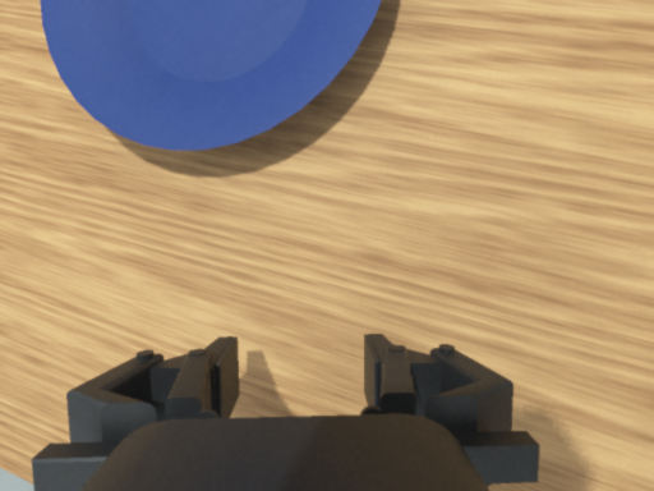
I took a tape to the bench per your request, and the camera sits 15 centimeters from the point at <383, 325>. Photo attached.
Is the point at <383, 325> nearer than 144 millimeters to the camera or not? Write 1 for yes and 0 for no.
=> 0
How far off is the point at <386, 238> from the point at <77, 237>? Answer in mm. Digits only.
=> 157
